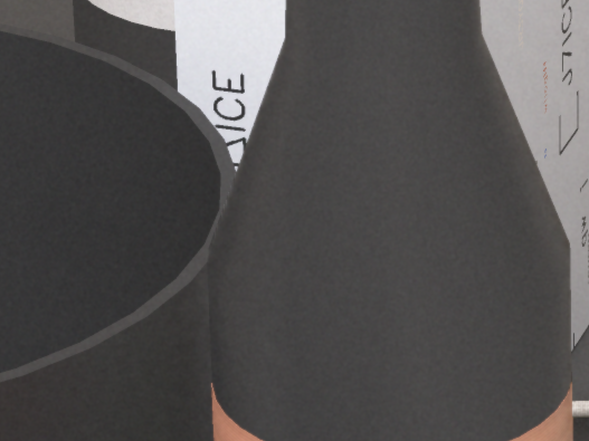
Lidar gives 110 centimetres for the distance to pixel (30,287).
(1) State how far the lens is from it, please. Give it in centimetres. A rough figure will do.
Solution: 110 centimetres
